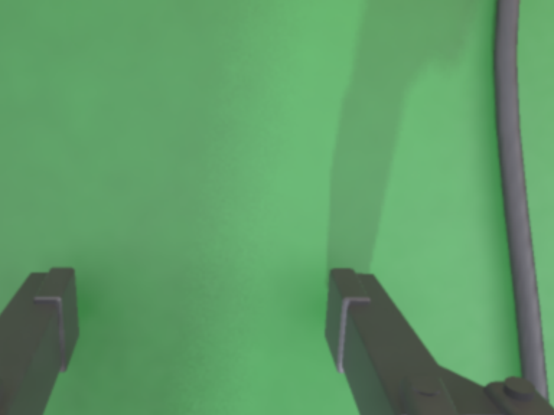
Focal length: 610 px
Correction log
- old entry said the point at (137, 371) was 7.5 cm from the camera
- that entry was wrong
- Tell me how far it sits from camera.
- 15.1 cm.
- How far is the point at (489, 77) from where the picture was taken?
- 16.9 cm.
